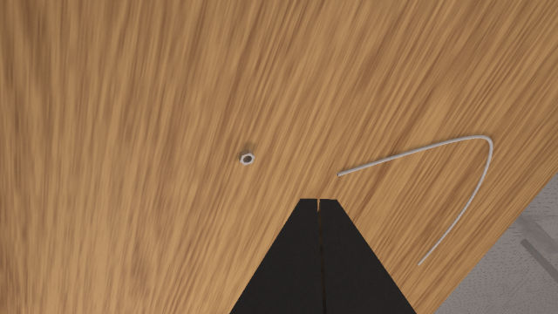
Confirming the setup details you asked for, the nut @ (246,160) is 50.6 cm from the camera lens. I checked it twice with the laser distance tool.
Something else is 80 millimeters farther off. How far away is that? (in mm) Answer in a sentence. It works out to 586 millimeters.
